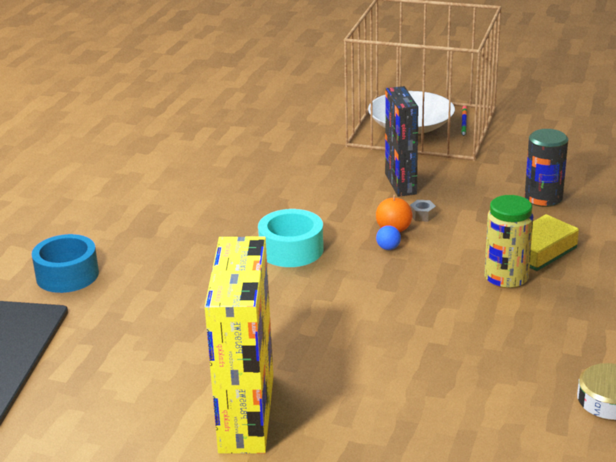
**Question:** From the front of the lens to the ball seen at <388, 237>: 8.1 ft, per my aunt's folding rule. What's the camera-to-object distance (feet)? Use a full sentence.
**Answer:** Relative to the camera, the ball seen at <388, 237> sits at a depth of 8.1 ft.

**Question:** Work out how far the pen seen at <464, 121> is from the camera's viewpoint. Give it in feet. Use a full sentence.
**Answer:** In camera coordinates, the pen seen at <464, 121> has a depth of 9.9 ft.

